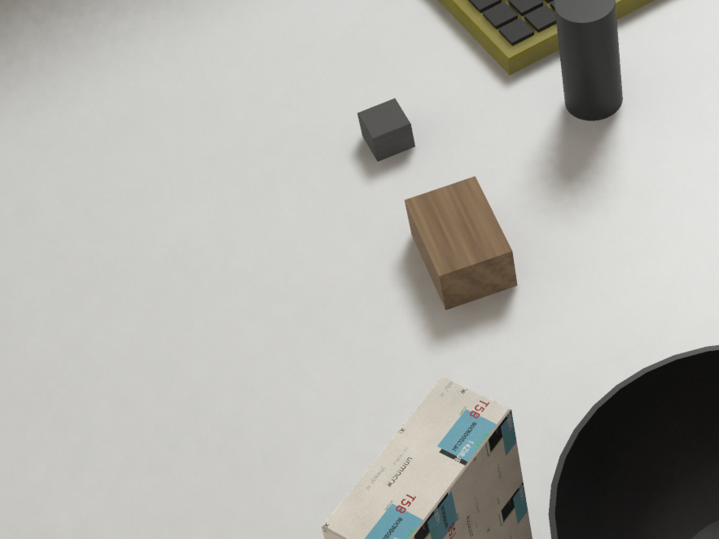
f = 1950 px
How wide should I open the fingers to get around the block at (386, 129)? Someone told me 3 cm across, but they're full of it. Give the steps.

Distance ≈ 117.1 cm
Endpoints: (364, 138), (408, 120)
Apparent size = √((408 − 364)² + (138 − 120)²) = 48 px
Actual size = distance × apparent size / focal length = 117.1 × 48 / 1950 = 2.9 cm
